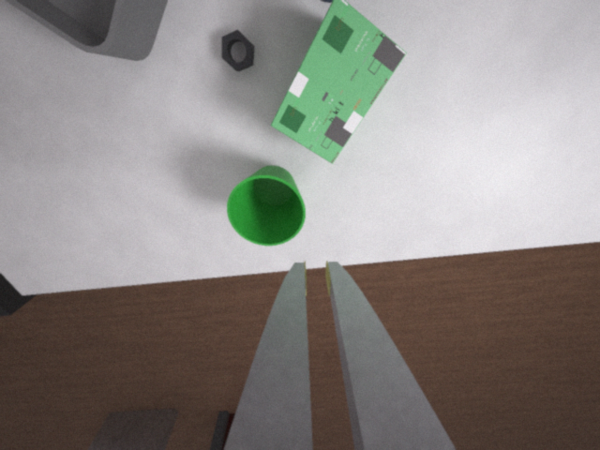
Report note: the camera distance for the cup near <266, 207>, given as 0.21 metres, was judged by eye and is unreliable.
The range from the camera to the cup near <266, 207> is 0.36 metres.
